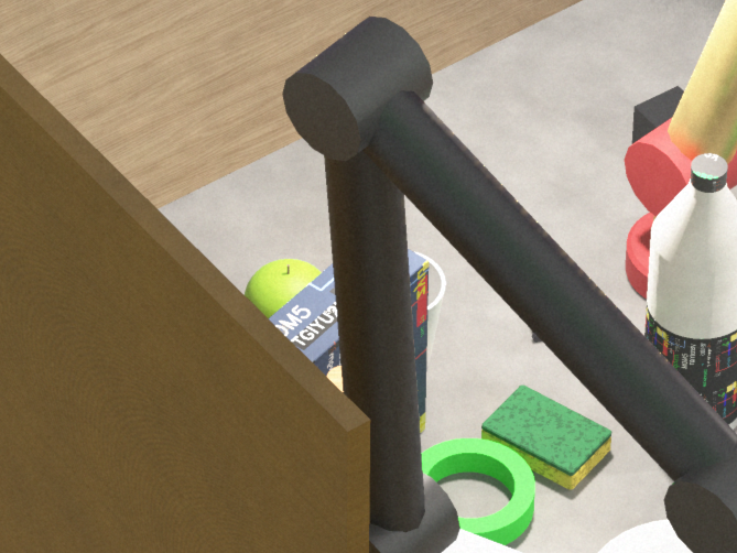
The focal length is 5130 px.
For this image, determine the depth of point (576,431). ~4.36 meters
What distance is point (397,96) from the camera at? ~3.74 meters
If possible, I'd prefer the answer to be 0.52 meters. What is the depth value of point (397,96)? ~3.74 meters
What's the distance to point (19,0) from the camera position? ~6.2 meters
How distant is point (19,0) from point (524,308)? ~2.55 meters
